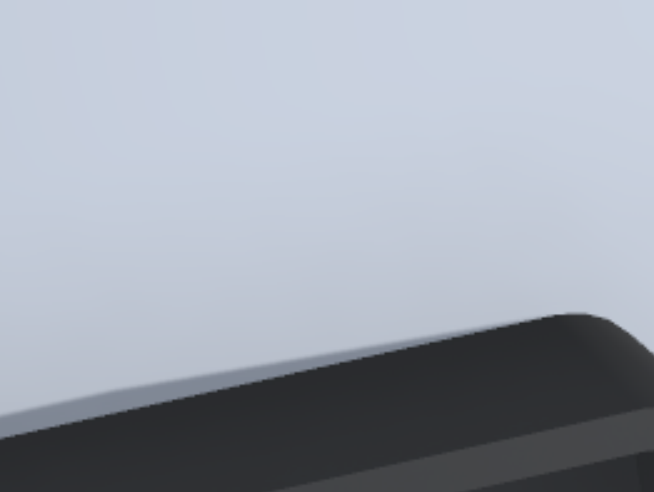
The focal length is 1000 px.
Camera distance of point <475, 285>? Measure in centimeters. 15.3 centimetres.
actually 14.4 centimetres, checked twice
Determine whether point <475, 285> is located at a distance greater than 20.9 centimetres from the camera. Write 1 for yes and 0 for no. 0
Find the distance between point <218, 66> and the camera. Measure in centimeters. 13.7 centimetres.
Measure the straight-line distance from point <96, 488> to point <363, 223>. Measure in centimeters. 5.1 centimetres.
